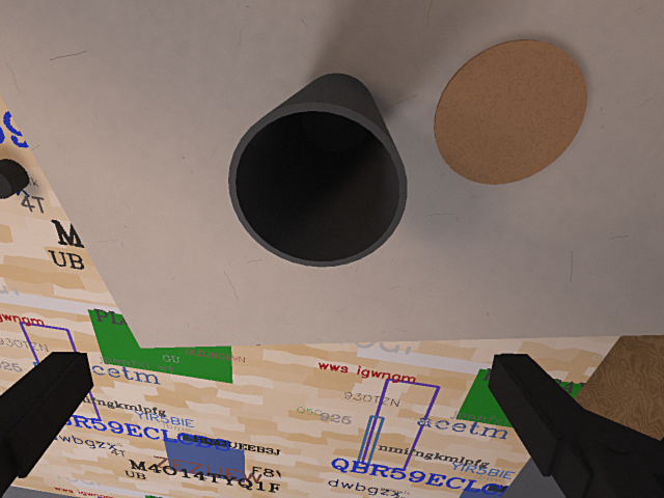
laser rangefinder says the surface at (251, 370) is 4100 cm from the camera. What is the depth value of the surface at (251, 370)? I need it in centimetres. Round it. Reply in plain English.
It looks closer to 40 cm, so I'd double-check that 4100 cm.

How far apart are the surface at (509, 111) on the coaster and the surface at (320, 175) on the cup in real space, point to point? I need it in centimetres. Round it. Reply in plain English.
Estimated: 12 cm.

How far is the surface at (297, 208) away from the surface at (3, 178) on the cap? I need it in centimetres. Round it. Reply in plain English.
Roughly 23 cm.

